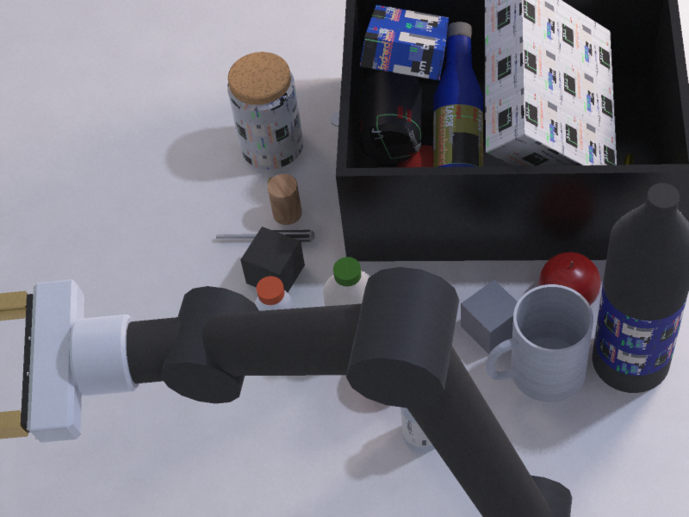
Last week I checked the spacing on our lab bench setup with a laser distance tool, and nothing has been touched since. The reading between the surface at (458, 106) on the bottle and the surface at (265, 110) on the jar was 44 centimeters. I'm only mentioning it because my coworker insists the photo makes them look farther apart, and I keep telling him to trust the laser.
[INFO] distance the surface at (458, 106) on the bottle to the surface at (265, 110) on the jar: 44 centimeters
